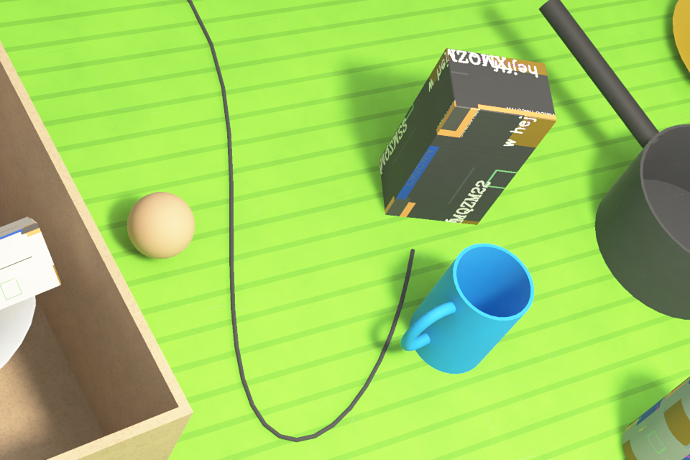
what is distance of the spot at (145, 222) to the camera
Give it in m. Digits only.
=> 1.058
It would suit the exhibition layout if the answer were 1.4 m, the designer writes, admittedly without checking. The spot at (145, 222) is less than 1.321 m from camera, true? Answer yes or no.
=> Yes.
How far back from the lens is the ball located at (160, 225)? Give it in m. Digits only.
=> 1.057
